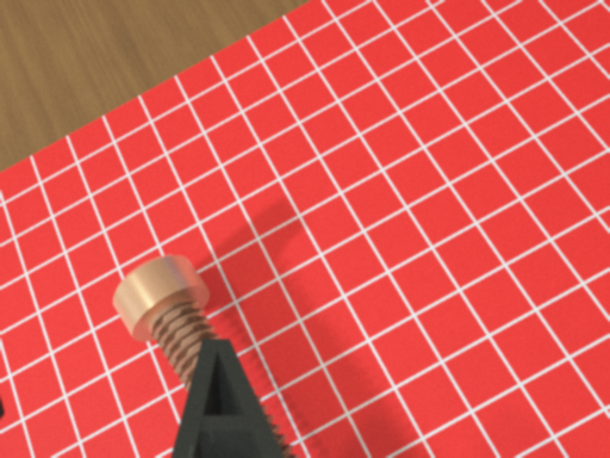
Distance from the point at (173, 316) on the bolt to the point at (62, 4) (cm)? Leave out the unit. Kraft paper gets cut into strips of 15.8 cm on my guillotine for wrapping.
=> 14.8
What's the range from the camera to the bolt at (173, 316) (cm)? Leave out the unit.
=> 16.7
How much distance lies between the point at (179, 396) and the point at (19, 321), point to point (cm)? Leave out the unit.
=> 6.2
